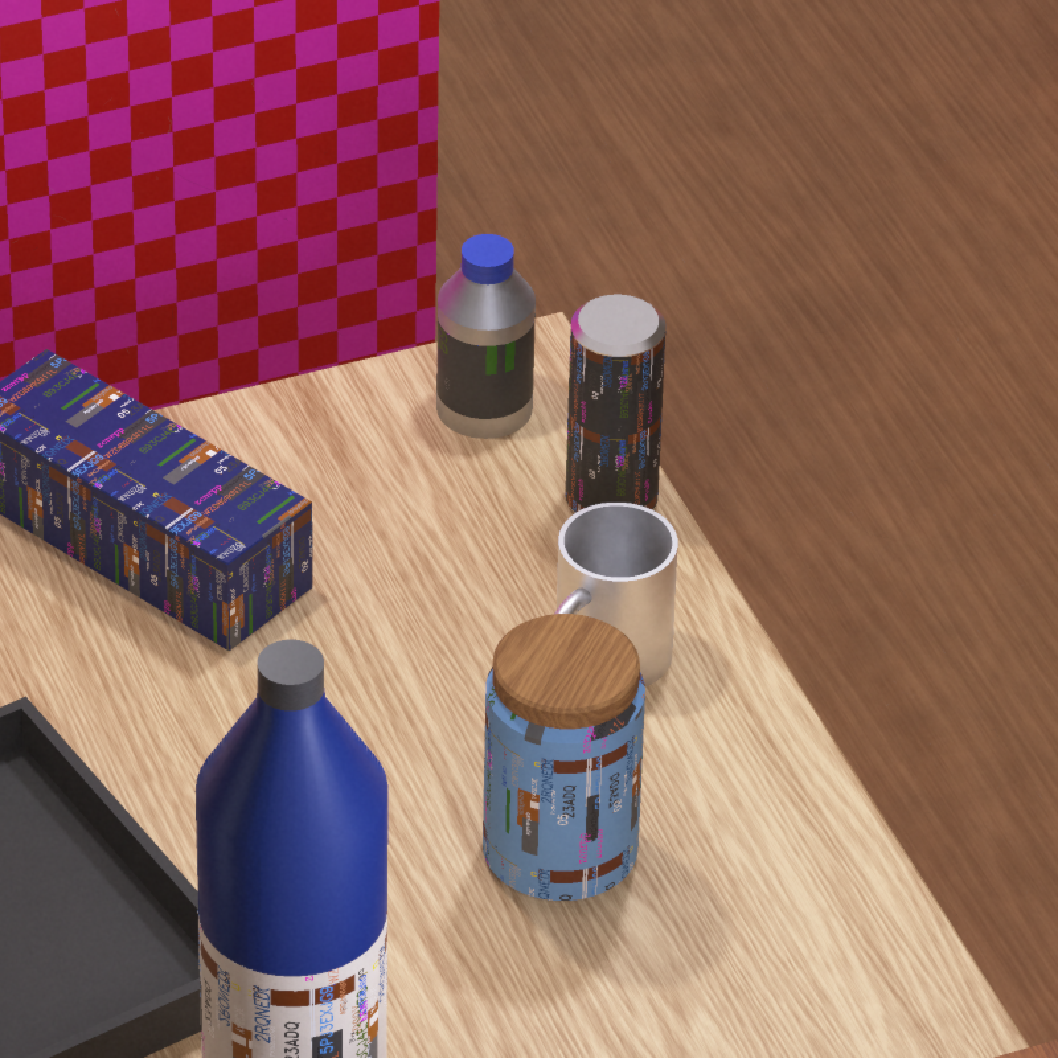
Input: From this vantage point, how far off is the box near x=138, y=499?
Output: Estimated at 3.31 meters.
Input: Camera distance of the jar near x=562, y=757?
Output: I'd estimate 3.09 meters.
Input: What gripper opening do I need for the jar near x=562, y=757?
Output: I'd say 0.08 meters.
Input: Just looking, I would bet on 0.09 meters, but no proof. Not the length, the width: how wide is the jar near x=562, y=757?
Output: Somewhere near 0.08 meters.
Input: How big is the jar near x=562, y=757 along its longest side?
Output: I'd say 0.15 meters.
